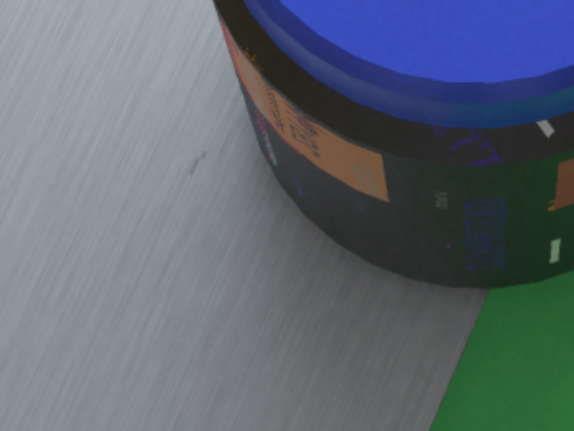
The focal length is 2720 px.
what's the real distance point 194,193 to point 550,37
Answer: 4.4 in
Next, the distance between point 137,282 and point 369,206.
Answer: 2.3 in
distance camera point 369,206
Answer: 14.9 in
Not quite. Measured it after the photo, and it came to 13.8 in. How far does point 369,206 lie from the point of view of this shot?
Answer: 13.8 in
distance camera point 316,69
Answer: 12.2 in
